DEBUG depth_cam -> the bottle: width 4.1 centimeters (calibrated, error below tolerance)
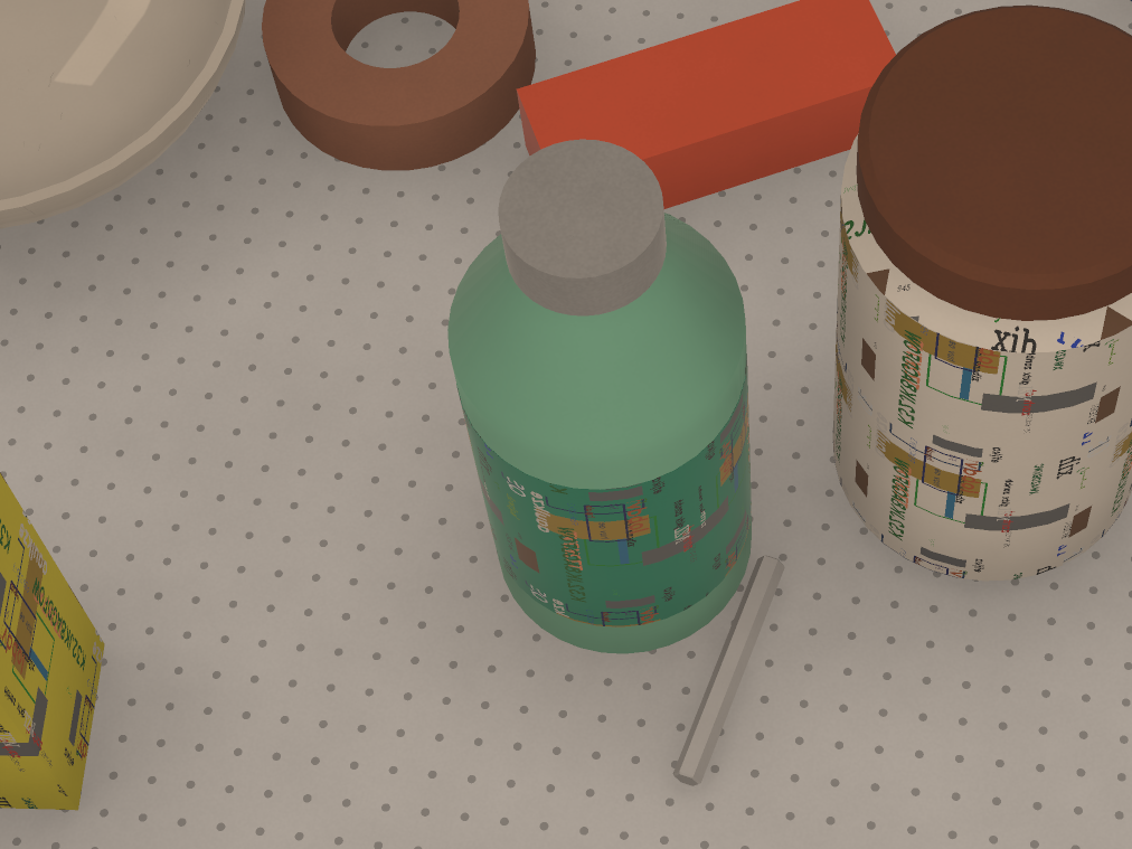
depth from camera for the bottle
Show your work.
Real size = 4.1 cm (from the question)
Opposite edges: (461, 402), (748, 391)
Apparent size = sqrt((748 - 461)^2 + (402 - 391)^2) = 287 px
Focal length ≈ 2510 px
Depth = focal length * real size / apparent size = 2510 * 4.1 / 287 = 35.9 cm
